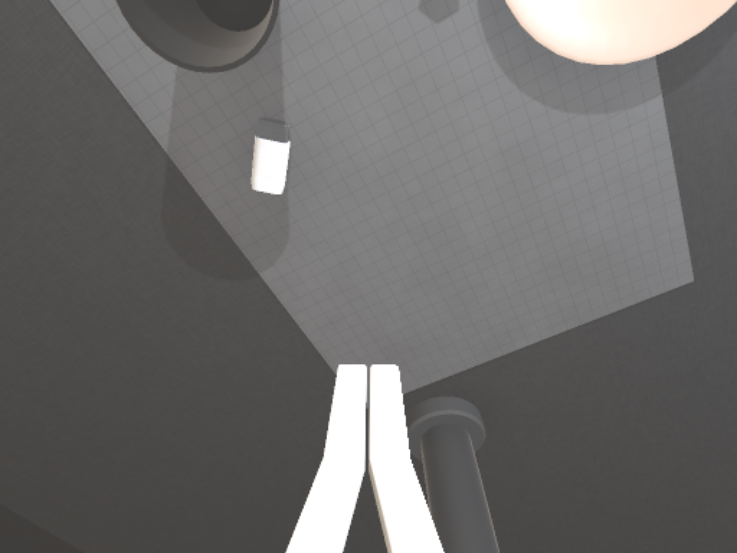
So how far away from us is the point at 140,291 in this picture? About 41.8 centimeters from the camera.
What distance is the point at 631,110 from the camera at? I'd say 34.3 centimeters.
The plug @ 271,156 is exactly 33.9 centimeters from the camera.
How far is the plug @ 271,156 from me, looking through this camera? 33.9 centimeters.
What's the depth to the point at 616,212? Depth: 38.6 centimeters.
